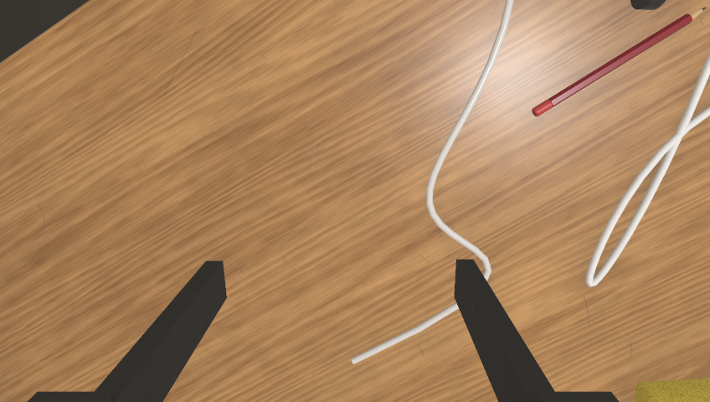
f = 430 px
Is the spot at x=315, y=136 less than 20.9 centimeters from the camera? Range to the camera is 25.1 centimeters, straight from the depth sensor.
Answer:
nope
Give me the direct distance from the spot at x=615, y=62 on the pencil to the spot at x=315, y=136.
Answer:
roughly 17.4 centimeters
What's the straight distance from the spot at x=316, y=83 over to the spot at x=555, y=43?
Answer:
roughly 13.7 centimeters
